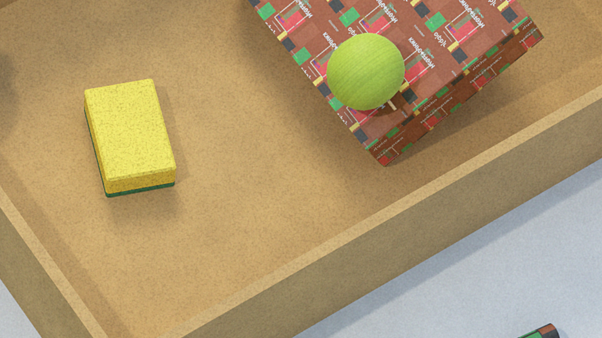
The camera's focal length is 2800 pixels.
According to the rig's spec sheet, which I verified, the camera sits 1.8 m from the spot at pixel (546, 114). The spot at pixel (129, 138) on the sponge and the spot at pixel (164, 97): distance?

0.06 m

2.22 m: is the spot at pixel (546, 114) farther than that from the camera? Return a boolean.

false

